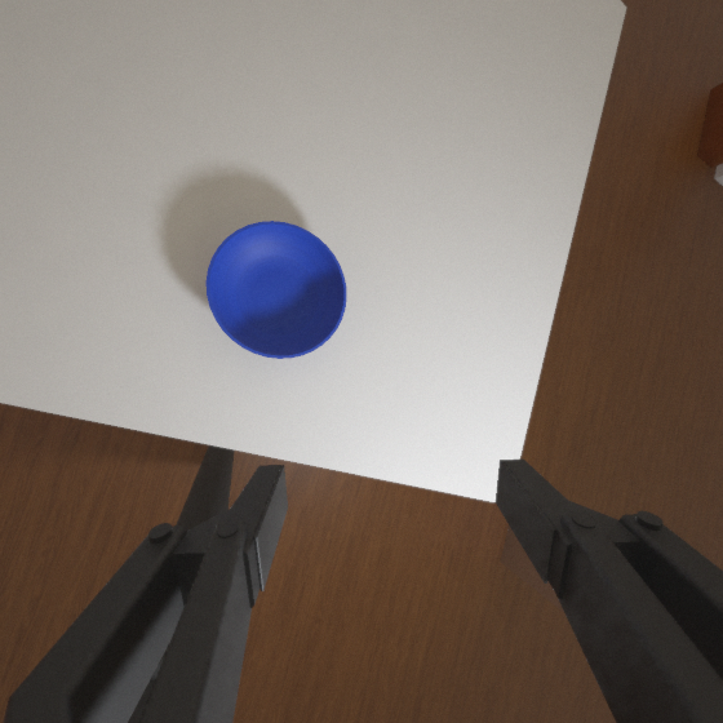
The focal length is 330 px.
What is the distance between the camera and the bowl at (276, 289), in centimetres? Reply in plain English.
Estimated at 35.3 cm.
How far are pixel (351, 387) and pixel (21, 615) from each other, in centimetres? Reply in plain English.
Estimated: 134.7 cm.
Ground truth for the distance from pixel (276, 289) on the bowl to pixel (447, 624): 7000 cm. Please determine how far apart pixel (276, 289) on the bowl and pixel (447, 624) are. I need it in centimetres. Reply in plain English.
About 173.1 cm, going by the photo. Is 7000 cm a typo?
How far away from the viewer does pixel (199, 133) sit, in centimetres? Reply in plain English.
Roughly 33 cm.
